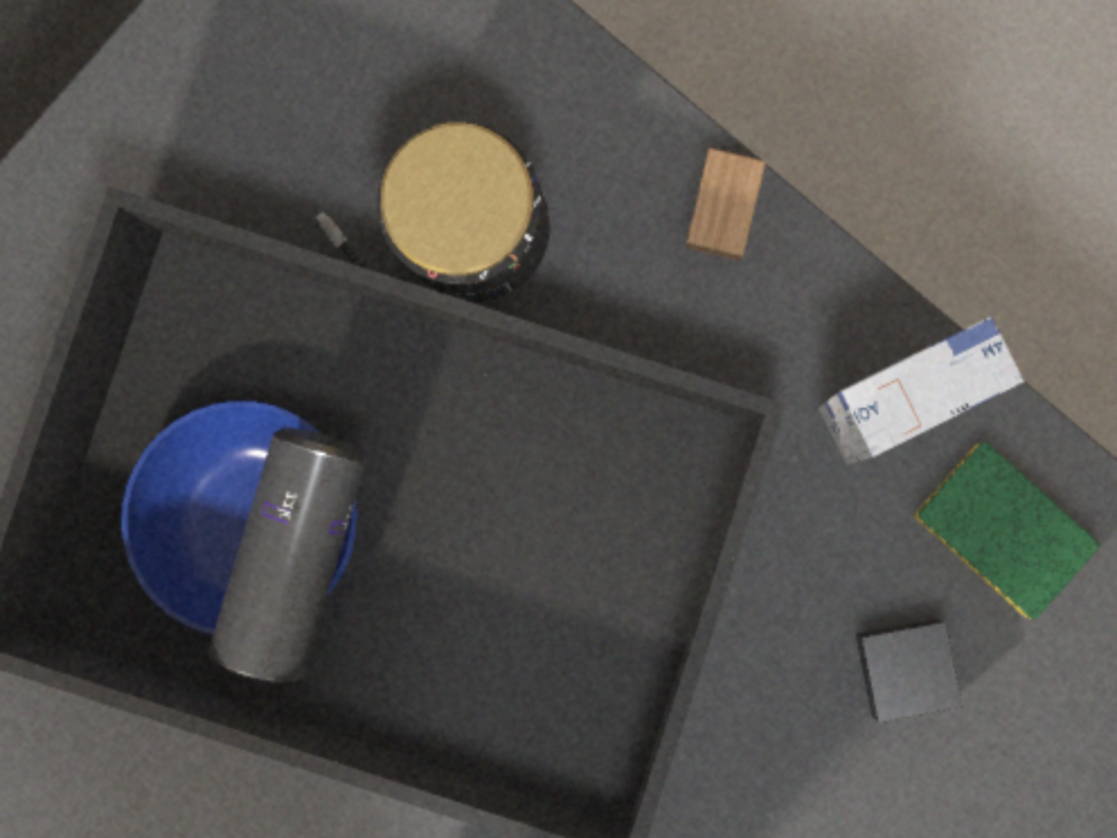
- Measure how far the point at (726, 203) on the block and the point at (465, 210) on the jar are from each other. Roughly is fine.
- Approximately 0.2 m.
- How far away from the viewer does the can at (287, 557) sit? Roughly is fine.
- Approximately 1.3 m.
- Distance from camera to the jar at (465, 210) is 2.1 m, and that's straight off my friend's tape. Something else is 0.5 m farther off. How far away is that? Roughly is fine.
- 2.6 m.
